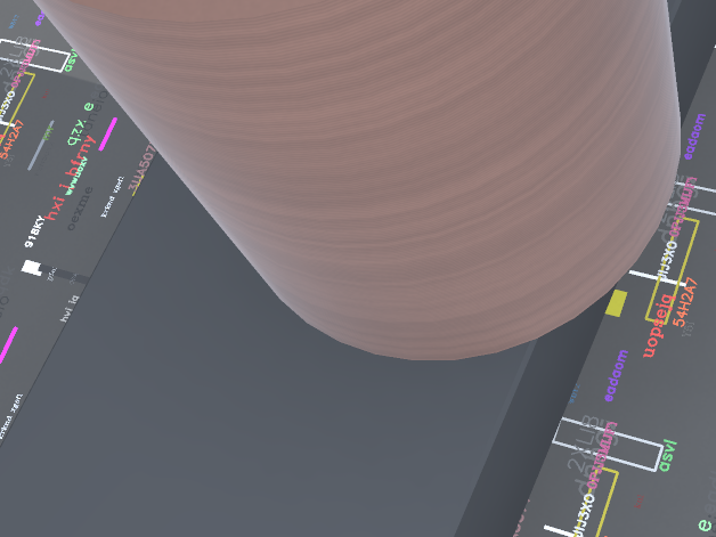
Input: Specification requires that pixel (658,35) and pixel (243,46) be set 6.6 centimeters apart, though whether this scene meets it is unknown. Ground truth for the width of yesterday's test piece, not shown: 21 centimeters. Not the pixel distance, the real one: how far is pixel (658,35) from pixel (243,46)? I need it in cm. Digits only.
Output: 7.4
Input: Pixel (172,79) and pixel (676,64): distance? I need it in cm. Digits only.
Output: 13.1
